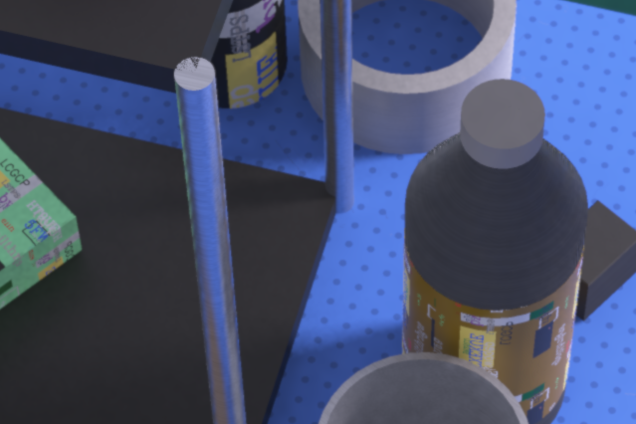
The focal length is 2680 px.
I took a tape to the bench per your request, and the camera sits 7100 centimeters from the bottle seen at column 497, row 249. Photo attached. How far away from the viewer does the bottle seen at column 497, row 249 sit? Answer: 7100 centimeters can't be right. It looks like about 98 centimeters.
